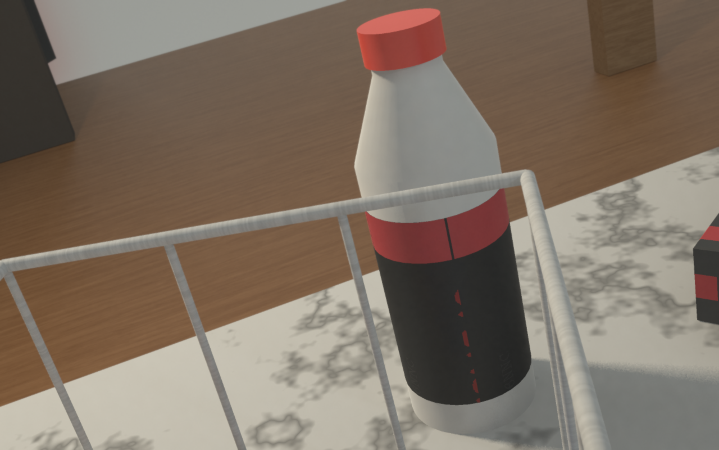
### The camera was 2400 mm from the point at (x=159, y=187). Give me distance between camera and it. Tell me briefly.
According to the information above, 2400 mm.

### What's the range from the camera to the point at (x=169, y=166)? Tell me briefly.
The camera is 2550 mm from the point at (x=169, y=166).

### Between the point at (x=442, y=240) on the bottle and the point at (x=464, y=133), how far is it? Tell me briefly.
Straight line: 35 mm.

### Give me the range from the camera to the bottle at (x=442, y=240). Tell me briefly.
The camera is 272 mm from the bottle at (x=442, y=240).

